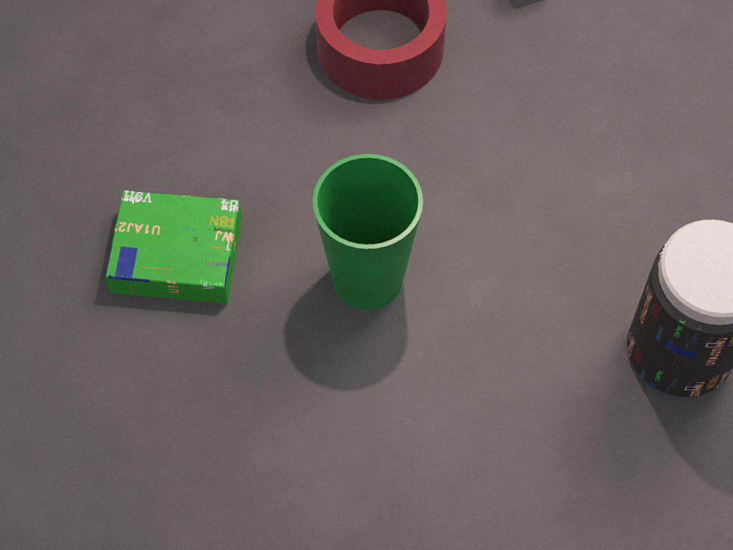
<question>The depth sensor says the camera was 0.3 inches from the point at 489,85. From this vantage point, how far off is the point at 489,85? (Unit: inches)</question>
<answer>That 0.3 inches doesn't fit this picture. I'd estimate 45.7 inches.</answer>
